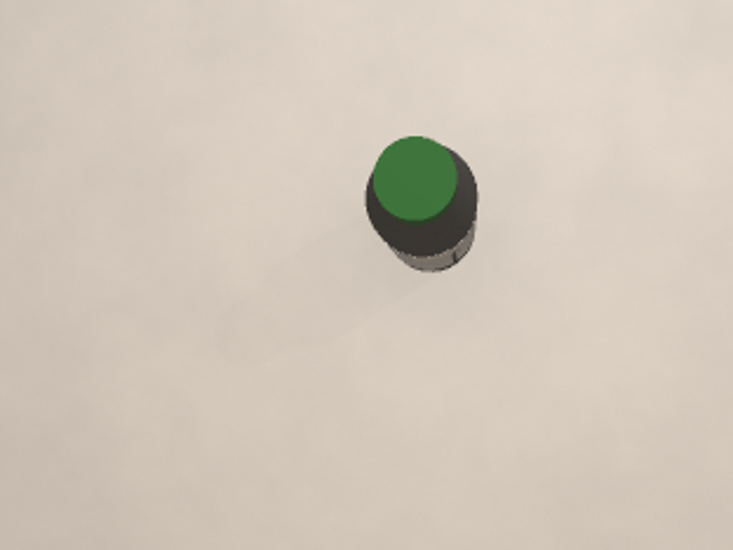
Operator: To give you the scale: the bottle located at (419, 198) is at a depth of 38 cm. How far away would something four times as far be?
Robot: 152 cm
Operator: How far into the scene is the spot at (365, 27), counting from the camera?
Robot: 57.2 cm
